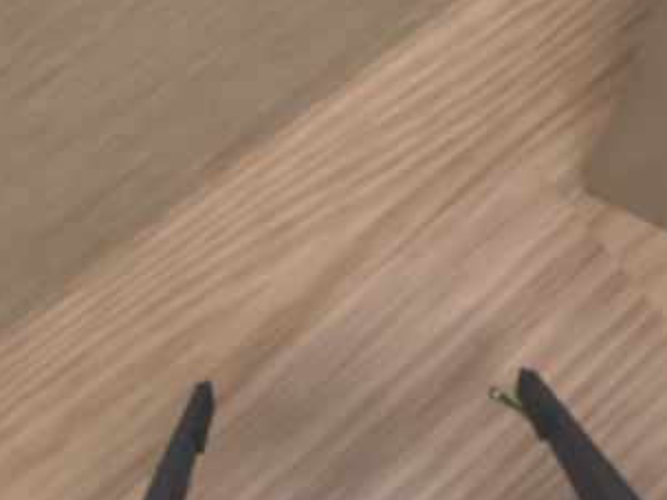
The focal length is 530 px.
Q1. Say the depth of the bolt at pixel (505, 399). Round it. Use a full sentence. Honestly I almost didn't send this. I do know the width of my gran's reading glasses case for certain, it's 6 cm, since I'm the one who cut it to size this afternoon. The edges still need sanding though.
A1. Relative to the camera, the bolt at pixel (505, 399) sits at a depth of 19 cm.

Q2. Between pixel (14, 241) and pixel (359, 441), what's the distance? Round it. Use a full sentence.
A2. In the real scene, pixel (14, 241) and pixel (359, 441) are separated by 101 cm, point to point.

